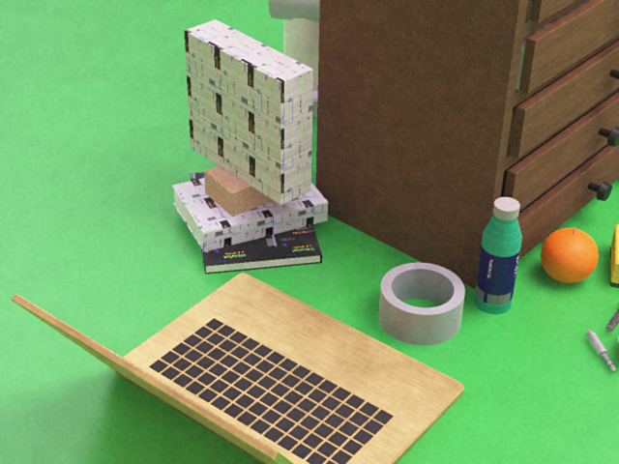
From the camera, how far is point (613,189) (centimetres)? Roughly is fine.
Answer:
158 cm, roughly.
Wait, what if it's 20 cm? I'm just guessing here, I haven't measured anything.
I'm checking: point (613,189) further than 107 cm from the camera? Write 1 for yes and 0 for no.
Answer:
1
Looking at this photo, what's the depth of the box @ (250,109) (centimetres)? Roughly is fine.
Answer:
Maybe 136 cm.
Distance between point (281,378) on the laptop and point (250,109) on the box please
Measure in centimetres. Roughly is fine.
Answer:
They're about 35 cm apart.
